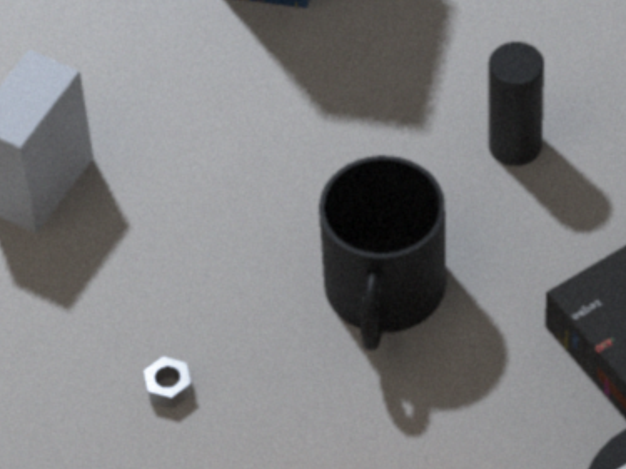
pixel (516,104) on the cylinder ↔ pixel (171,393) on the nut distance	0.28 metres
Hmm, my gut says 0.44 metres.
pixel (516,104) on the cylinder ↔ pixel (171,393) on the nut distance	0.28 metres
